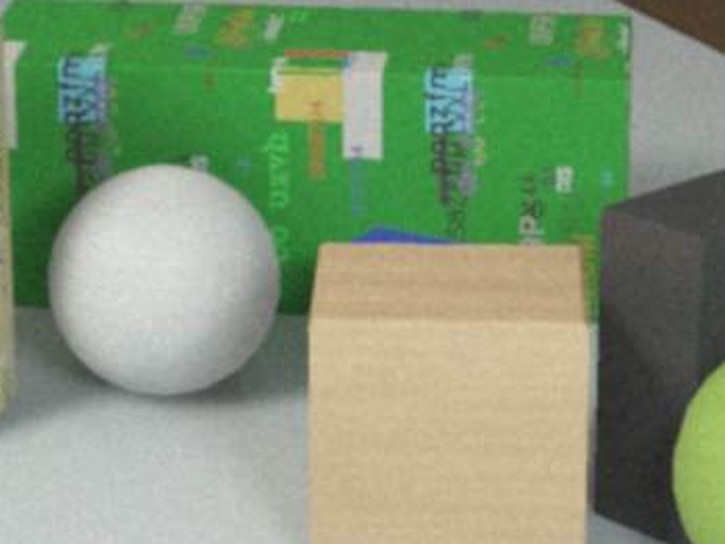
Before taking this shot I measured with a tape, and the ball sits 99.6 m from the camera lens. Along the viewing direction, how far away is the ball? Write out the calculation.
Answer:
99.6 m can't be right, so I'll go by the picture.
True size ≈ 6.2 cm
Endpoints: (50, 280), (277, 280)
Size in pixels = 277 − 50 = 227 px
Focal length ≈ 3610 px
Distance = focal length × true size / size in pixels = 3610 × 6.2 / 227 = 98.6 cm
